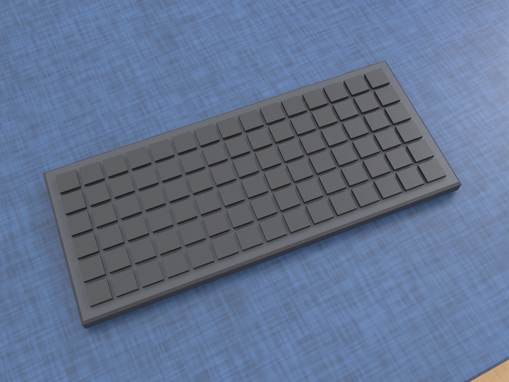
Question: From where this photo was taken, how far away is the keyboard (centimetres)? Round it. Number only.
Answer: 45

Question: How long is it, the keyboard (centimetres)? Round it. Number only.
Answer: 30

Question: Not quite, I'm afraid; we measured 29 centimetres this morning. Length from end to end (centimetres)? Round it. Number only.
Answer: 29

